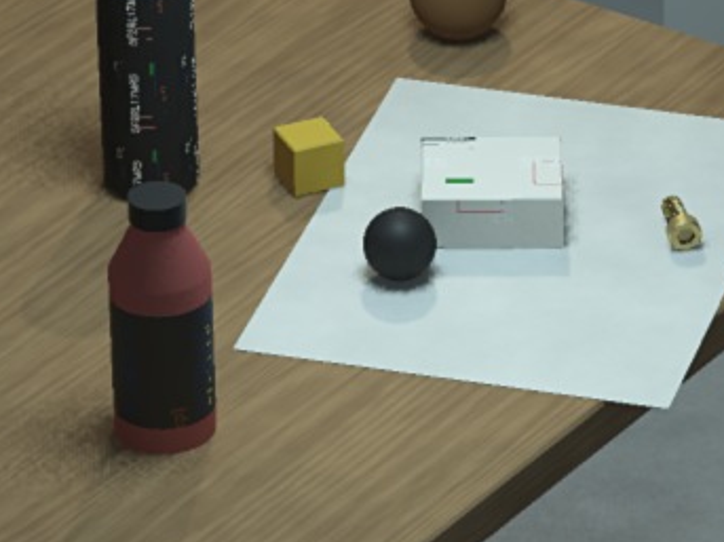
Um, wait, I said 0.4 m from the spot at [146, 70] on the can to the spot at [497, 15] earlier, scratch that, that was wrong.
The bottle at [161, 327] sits 3.36 m from the camera.
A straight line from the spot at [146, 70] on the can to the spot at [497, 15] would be 0.27 m long.
